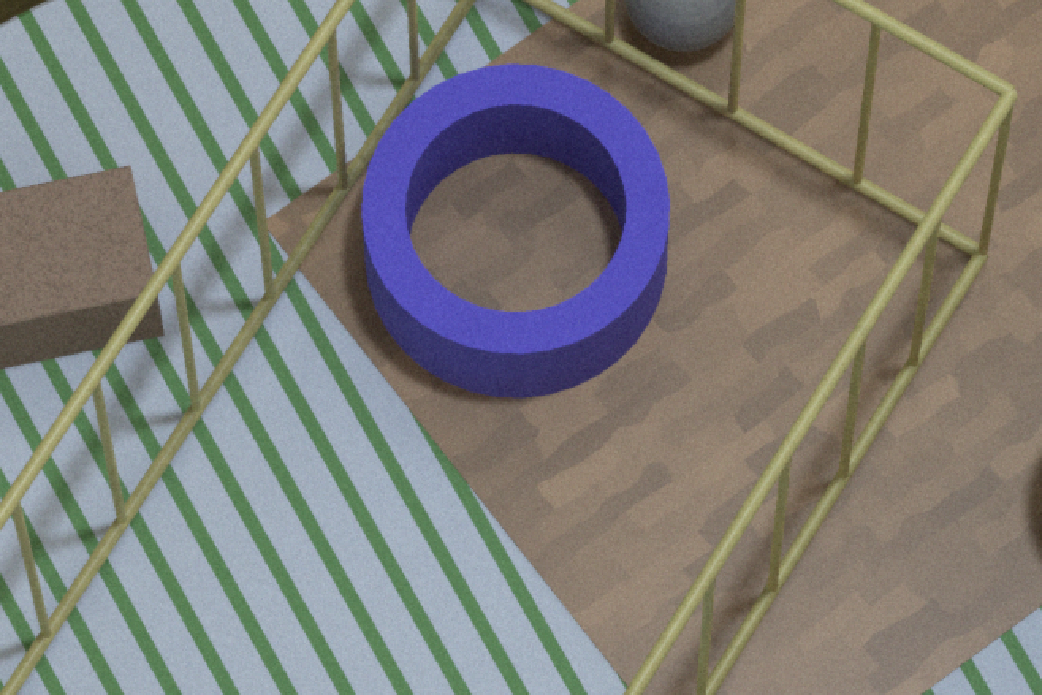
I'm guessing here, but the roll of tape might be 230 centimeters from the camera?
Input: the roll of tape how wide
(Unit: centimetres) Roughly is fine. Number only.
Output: 10
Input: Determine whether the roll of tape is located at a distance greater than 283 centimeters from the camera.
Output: no
